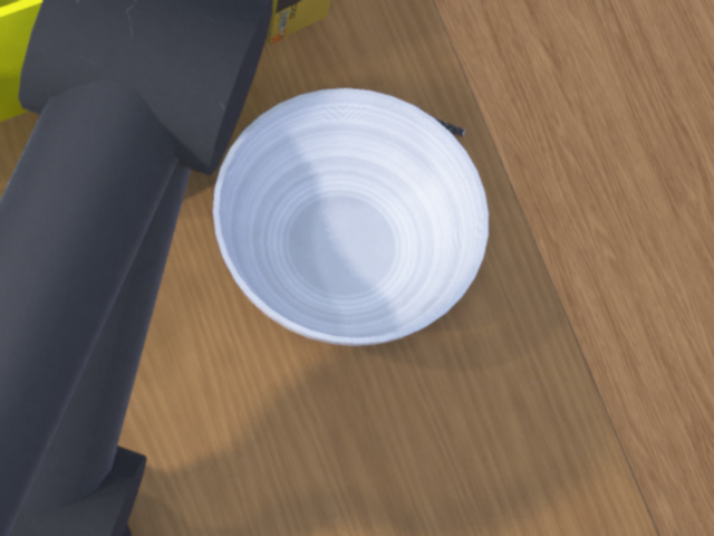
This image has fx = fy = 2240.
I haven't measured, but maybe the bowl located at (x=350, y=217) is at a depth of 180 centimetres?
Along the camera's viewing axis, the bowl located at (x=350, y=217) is 125 centimetres out.
